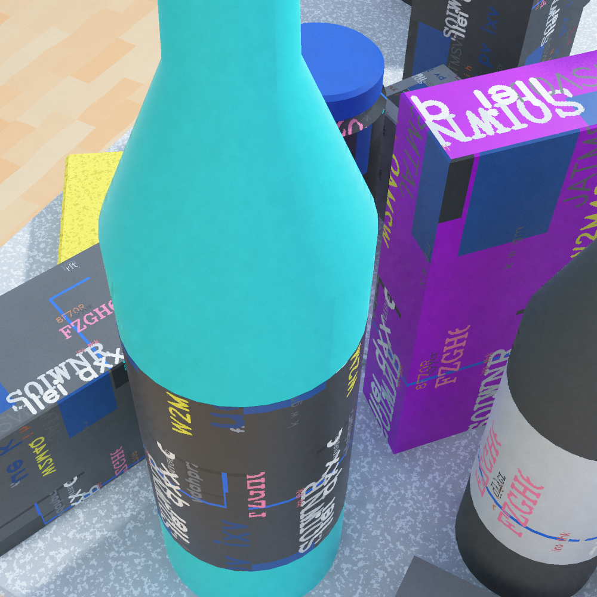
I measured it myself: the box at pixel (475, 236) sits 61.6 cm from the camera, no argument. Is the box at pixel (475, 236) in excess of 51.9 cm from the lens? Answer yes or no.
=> Yes
